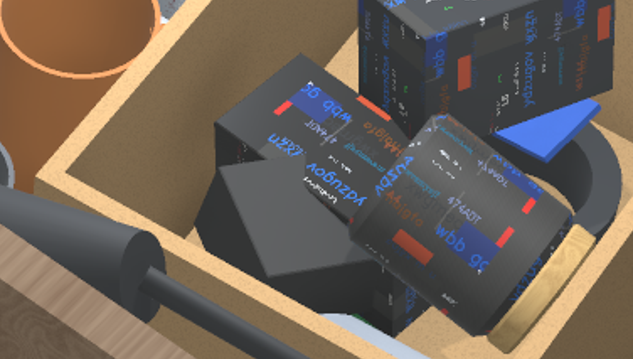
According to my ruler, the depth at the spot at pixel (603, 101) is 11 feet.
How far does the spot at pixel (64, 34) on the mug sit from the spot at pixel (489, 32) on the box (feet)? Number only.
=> 1.3
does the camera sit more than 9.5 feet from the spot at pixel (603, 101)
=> Yes
